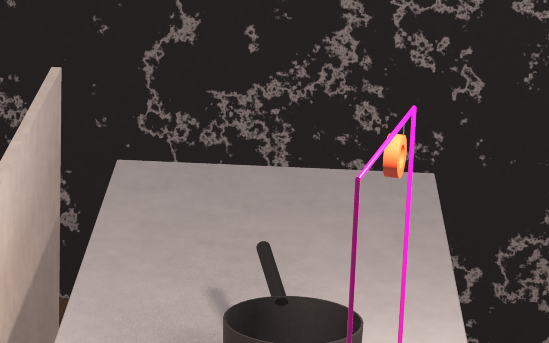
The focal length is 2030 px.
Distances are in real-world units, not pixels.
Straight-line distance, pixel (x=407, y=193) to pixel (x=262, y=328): 0.4m.
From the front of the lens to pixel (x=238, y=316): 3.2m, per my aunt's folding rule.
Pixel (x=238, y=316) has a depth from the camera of 3.2m.
